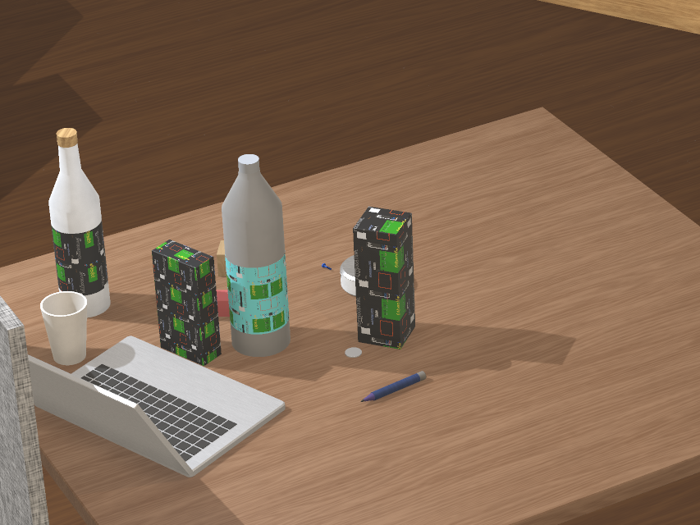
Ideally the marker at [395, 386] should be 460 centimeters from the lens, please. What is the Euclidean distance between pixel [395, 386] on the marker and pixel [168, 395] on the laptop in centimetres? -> Straight line: 33 centimeters.
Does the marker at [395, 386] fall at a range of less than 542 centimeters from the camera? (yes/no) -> Yes
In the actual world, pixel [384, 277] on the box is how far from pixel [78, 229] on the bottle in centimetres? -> It's about 47 centimeters.
